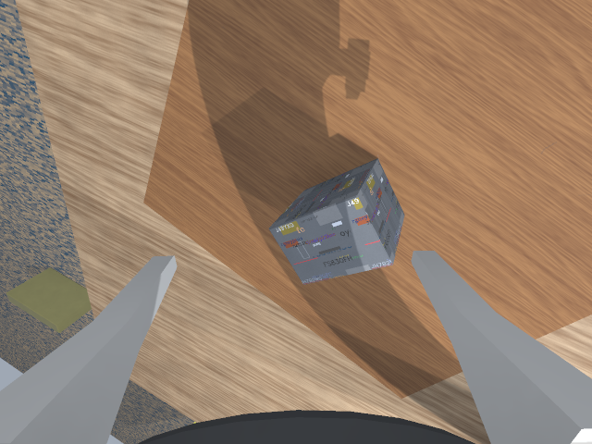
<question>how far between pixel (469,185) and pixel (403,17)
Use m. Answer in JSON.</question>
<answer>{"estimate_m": 0.114}</answer>
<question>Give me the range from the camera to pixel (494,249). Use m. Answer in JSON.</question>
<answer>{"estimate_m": 0.225}</answer>
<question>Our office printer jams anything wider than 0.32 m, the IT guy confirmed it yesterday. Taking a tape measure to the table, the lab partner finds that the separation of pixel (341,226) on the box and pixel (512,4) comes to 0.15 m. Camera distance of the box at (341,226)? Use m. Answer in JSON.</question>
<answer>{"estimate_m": 0.19}</answer>
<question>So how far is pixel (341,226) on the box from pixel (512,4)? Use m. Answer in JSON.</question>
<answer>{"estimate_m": 0.15}</answer>
